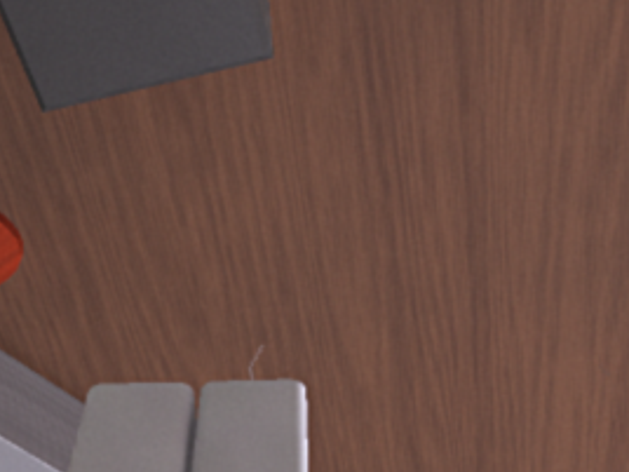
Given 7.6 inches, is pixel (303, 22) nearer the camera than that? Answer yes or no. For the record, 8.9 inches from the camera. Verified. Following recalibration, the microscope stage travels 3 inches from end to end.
no

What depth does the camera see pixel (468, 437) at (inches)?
12.1 inches

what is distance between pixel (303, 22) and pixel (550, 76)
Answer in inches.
2.6 inches

